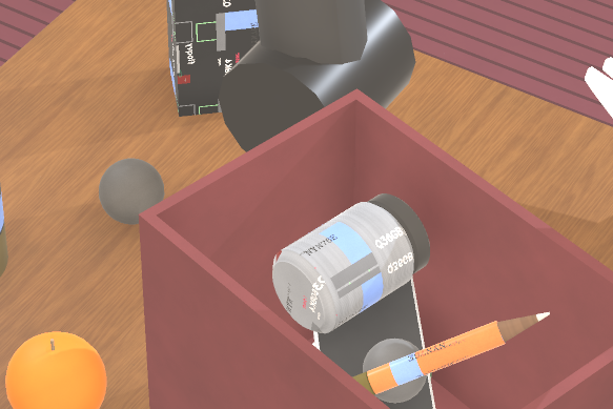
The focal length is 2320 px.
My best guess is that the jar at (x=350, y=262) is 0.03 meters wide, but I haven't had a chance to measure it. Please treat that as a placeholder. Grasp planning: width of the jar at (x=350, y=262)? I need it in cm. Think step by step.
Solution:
Depth ~ 158.6 cm
Edge pixels: (326, 222), (376, 302)
Span in pixels = sqrt((376 - 326)**2 + (302 - 222)**2) = 94 px
Physical span = depth * span in pixels / focal length = 158.6 * 94 / 2320 = 6.4 cm
